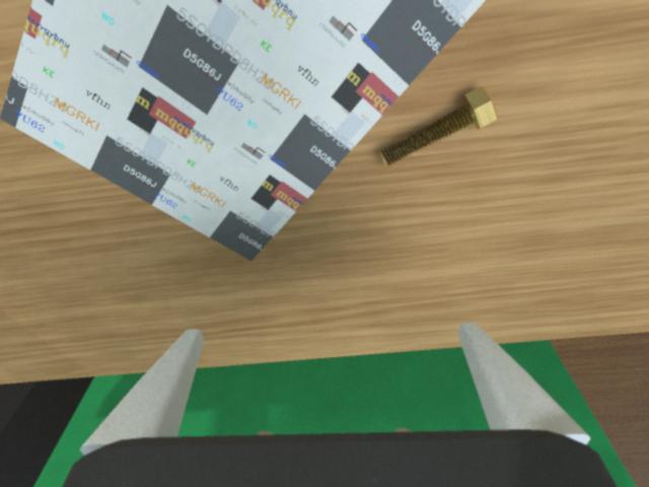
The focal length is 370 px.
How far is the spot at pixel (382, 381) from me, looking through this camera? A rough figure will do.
65 centimeters.
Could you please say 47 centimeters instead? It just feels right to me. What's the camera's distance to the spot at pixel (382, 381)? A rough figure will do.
65 centimeters.
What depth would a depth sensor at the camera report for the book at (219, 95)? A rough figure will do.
17 centimeters.
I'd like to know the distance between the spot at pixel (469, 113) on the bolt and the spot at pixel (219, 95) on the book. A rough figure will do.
13 centimeters.
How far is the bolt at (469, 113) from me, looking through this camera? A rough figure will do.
19 centimeters.
